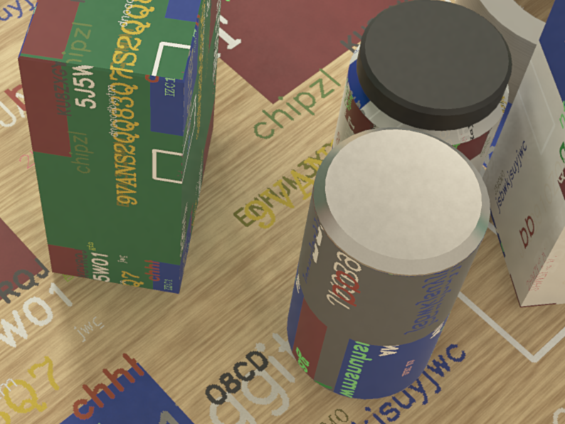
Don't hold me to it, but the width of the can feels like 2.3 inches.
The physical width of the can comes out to 2.5 inches.
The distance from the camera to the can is 16.6 inches.
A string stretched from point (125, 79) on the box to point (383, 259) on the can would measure 4.5 inches.
